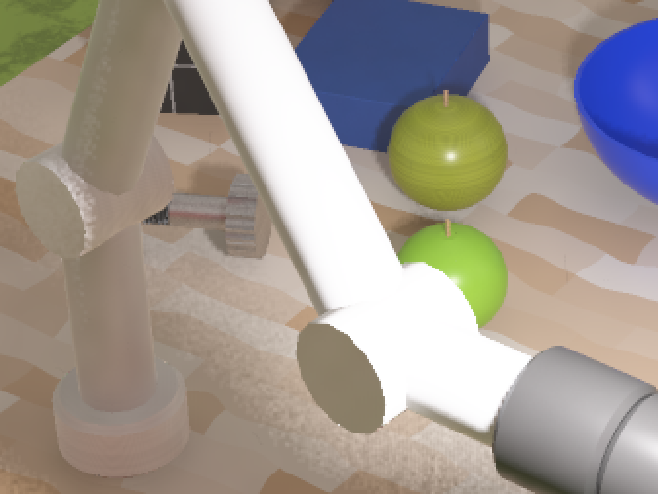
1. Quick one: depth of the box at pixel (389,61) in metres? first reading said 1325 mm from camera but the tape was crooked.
1.66 m.
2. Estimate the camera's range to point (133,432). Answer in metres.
1.382 m.
